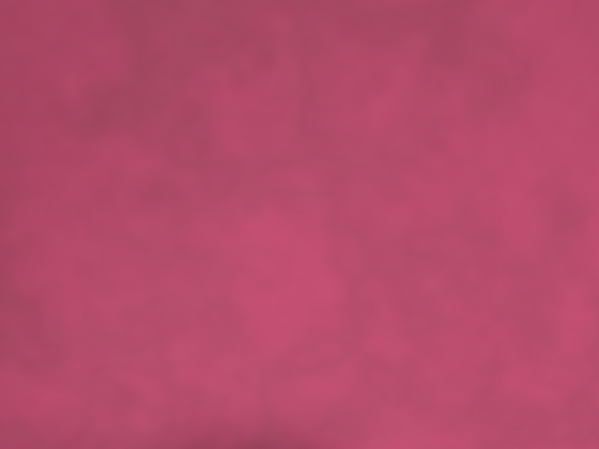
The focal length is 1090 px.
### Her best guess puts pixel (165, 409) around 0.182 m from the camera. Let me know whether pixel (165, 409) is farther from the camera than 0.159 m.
No.

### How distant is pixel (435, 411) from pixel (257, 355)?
0.021 m.

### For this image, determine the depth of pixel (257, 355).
0.118 m.

